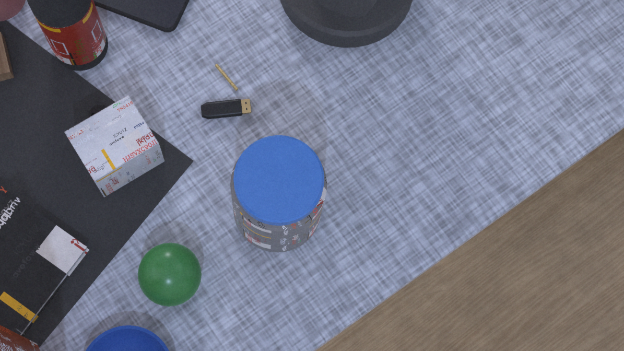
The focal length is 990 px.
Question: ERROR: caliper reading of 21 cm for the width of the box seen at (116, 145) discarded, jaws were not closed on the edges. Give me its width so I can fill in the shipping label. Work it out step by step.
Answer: Distance from the camera: about 89.3 cm
Endpoints: (84, 164), (148, 126)
Span in pixels = sqrt((148 - 84)^2 + (164 - 126)^2) = 74 px
True span = distance from the camera * span in pixels / focal length = 89.3 * 74 / 990 = 6.7 cm
